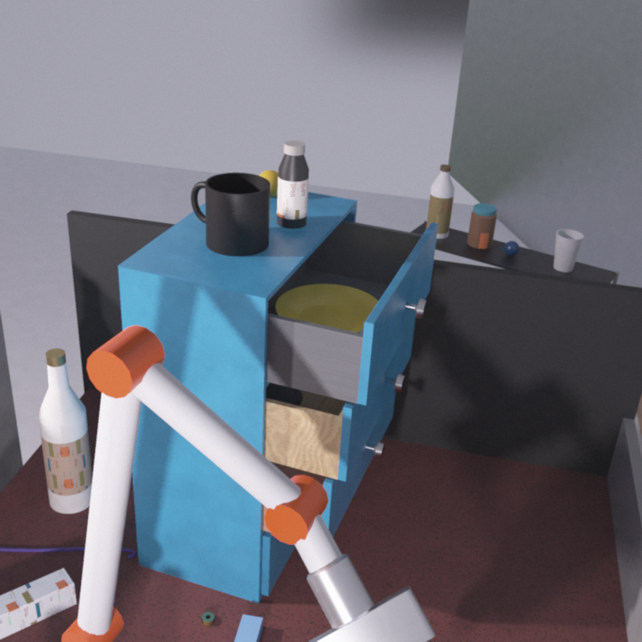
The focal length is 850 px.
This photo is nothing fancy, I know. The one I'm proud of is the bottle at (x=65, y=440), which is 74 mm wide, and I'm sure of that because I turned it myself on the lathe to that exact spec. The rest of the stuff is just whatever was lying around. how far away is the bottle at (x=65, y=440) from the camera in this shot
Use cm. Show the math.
Real size ~ 7.4 cm (given)
Opposite edges: (40, 433), (87, 428)
Apparent size = sqrt((87 - 40)**2 + (433 - 428)**2) = 47 px
Depth = focal length * real size / apparent size = 850 * 7.4 / 47 = 133.8 cm
